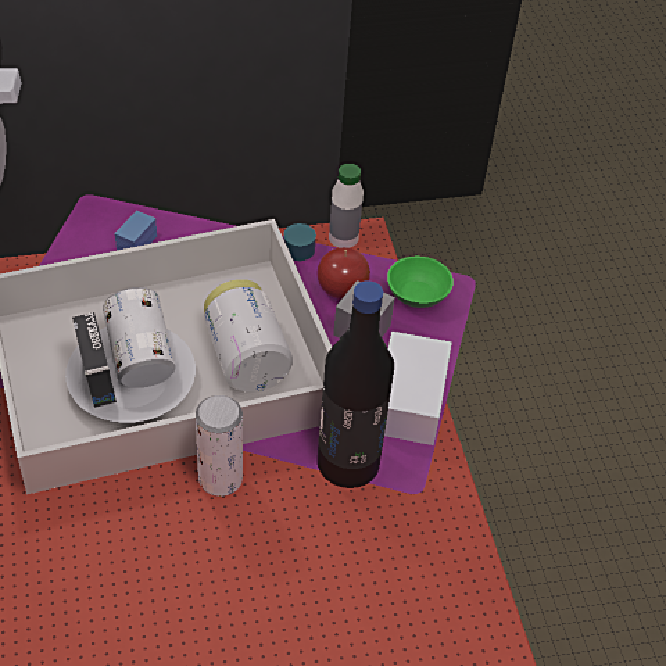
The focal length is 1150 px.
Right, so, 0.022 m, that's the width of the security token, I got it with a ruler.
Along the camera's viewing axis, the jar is 1.4 m out.
